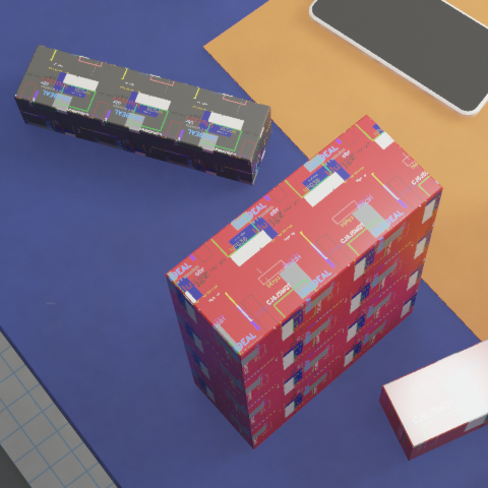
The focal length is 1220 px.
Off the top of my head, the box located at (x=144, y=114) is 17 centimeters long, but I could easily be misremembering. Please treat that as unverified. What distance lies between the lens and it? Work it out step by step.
Real span ≈ 18.6 cm
Endpoints: (22, 80), (266, 147)
Span in pixels = √((266 - 22)² + (147 - 80)²) = 253 px
Distance = focal length · real span / span in pixels = 1220 · 18.6 / 253 = 89.7 cm
